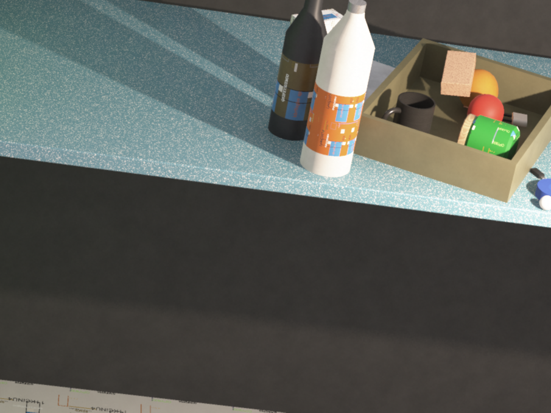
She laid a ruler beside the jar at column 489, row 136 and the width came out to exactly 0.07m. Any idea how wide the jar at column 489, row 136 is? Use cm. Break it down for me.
Real size = 7.0 cm (your figure)
There's nothing to calculate: the width is 7.0 cm.
